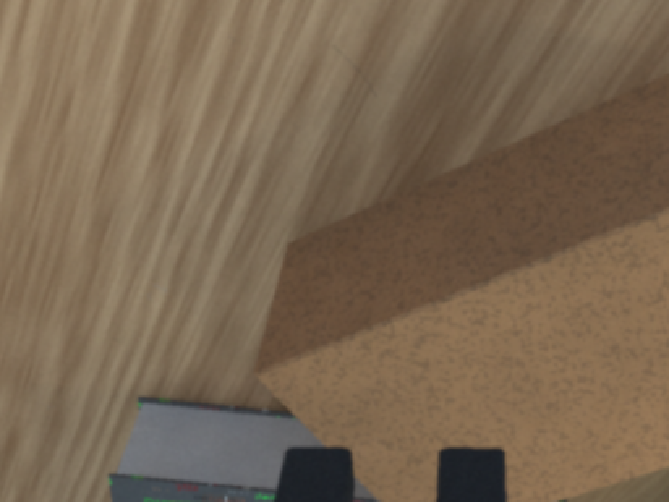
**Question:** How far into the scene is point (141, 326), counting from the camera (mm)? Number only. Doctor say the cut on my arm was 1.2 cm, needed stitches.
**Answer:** 315

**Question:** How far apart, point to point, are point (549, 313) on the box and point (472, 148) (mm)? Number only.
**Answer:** 58

